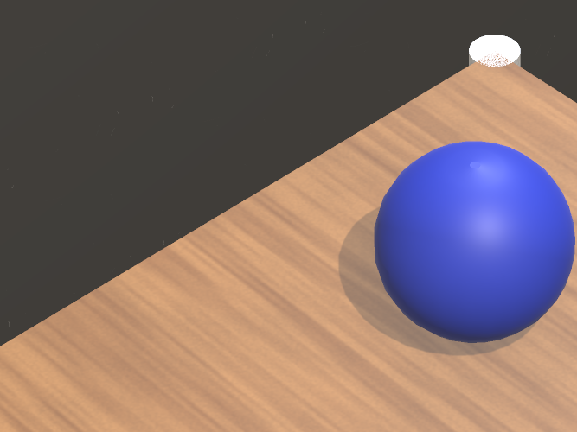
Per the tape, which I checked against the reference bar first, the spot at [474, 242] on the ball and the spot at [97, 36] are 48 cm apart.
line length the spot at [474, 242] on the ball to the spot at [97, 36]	48 cm.
